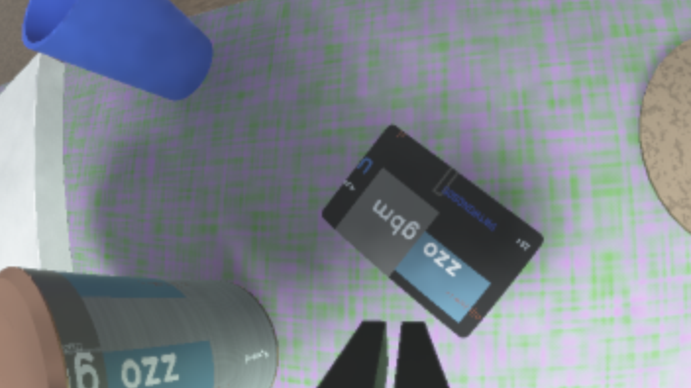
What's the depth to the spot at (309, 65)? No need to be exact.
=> Approx. 23 centimeters
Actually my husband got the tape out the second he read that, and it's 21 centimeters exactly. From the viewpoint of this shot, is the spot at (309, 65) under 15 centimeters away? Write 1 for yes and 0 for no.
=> 0
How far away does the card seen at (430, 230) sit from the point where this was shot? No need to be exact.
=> Approx. 17 centimeters
